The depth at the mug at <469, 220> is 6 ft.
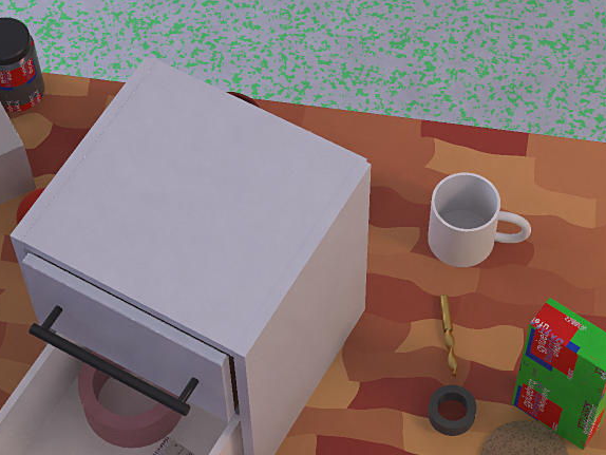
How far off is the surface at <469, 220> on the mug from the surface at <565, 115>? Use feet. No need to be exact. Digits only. 4
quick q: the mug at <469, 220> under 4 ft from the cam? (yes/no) no
